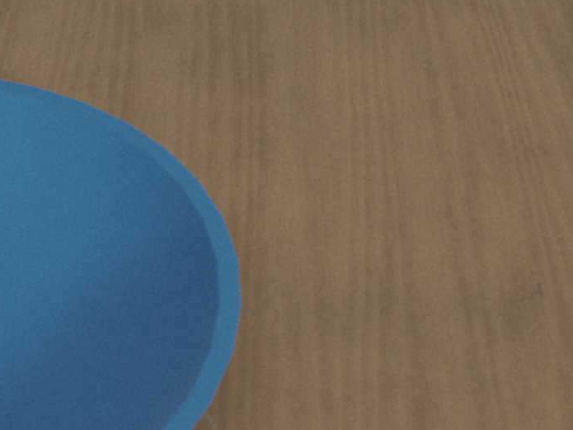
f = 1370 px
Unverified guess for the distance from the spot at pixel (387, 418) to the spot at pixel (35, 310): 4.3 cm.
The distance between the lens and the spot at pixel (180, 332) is 19.4 cm.
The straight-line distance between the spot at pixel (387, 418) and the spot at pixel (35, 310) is 5.7 cm.
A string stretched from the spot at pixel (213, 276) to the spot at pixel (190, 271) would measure 0.8 cm.
